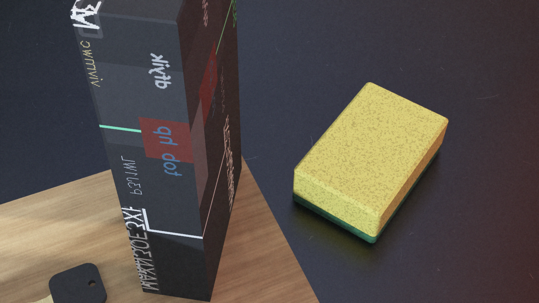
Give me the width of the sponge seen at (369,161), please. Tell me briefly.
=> Close to 6.1 cm.
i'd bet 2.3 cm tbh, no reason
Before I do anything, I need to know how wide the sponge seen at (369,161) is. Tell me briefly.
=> Just about 6.1 cm.
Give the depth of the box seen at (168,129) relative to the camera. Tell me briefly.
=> Somewhere near 28.7 cm.
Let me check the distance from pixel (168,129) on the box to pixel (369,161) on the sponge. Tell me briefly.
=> Around 16.6 cm, point to point.
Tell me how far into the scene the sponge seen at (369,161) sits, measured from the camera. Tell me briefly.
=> About 42.1 cm from the camera.
